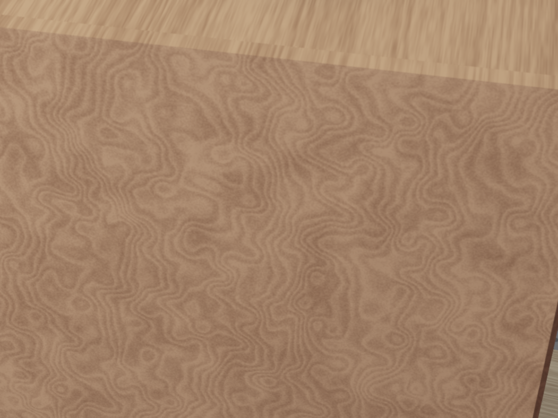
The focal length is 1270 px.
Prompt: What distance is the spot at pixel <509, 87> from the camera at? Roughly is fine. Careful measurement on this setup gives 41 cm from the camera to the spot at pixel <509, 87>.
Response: That's given as 41 cm.

